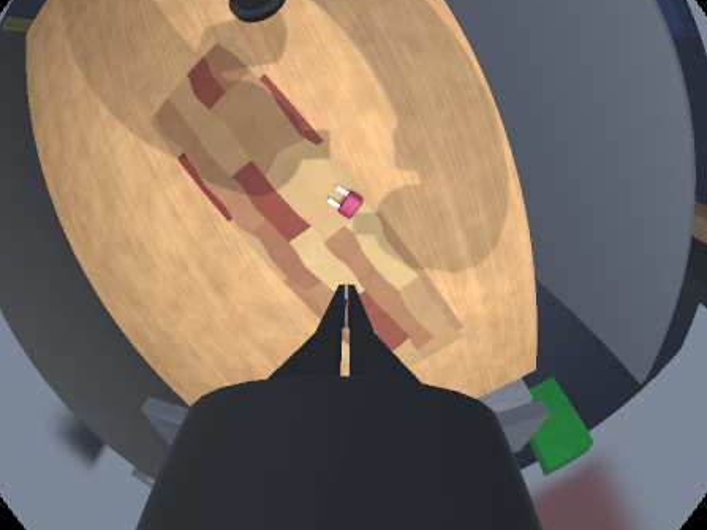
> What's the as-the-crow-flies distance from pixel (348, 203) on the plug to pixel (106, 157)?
19.9 inches
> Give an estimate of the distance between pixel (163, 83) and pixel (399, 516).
21.3 inches
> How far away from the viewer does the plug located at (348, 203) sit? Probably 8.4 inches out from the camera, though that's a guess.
14.6 inches
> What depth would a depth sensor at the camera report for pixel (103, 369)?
16.4 inches
